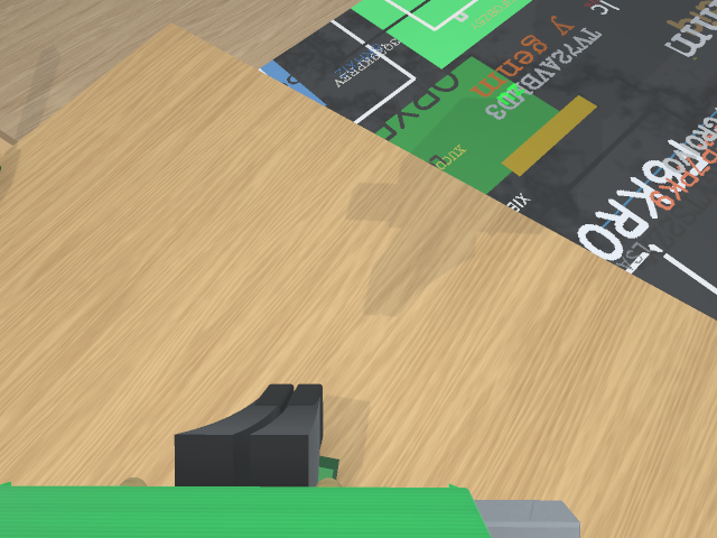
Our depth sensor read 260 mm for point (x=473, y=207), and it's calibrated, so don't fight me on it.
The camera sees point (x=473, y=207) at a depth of 260 mm.
